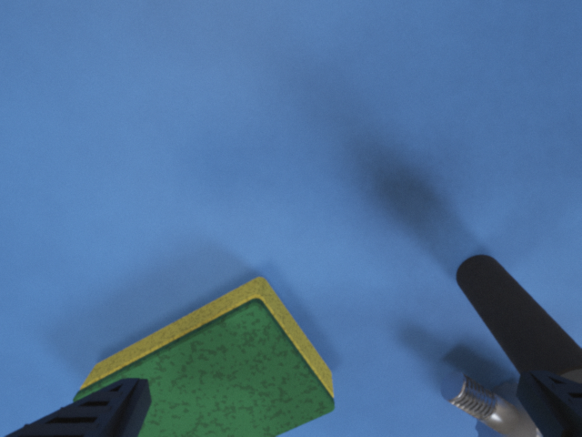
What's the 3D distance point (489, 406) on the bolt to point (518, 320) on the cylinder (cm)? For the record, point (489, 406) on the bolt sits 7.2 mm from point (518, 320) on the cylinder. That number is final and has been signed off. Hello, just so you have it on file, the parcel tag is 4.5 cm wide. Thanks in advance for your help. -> 7.2 mm can't be right. It looks like about 7.2 cm.
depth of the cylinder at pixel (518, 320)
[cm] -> roughly 15.4 cm
